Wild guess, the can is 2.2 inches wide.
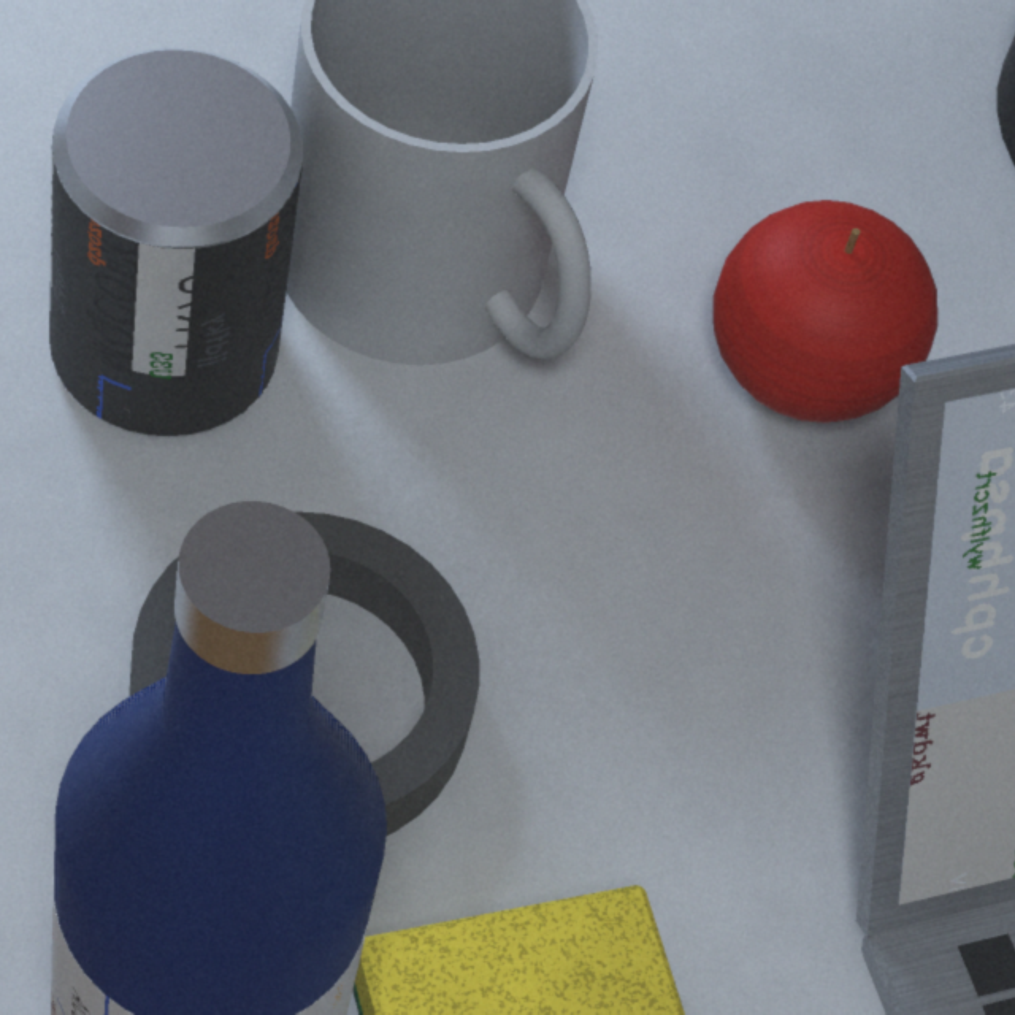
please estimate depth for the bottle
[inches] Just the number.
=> 25.4
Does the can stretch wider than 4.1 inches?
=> No.
